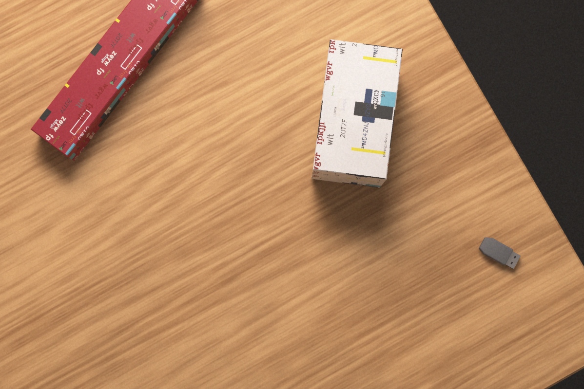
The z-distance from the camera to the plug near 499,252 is 99.2 centimeters.
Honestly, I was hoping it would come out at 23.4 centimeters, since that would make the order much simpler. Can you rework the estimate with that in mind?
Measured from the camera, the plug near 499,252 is 99.2 centimeters away.
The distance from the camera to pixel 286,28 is 102.1 centimeters.
